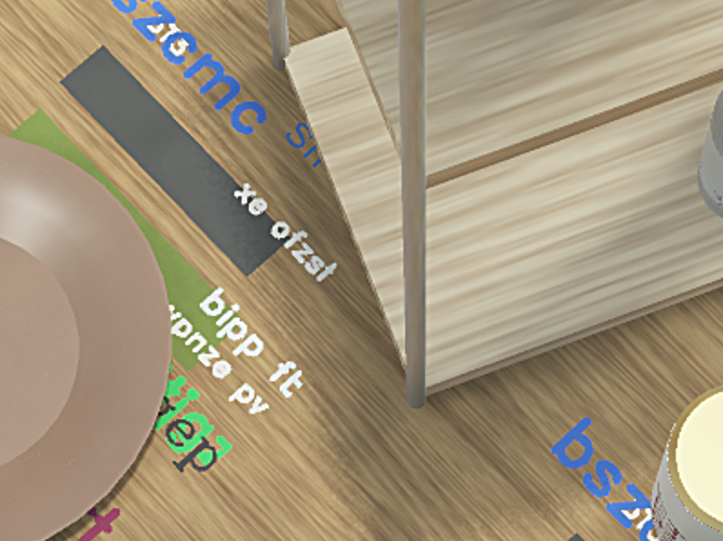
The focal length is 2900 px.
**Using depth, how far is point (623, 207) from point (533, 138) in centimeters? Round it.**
33 centimetres

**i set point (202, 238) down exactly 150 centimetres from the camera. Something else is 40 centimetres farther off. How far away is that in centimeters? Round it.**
190 centimetres

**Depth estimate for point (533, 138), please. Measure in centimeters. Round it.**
116 centimetres

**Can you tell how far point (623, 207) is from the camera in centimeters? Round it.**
148 centimetres

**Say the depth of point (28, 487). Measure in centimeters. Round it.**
145 centimetres

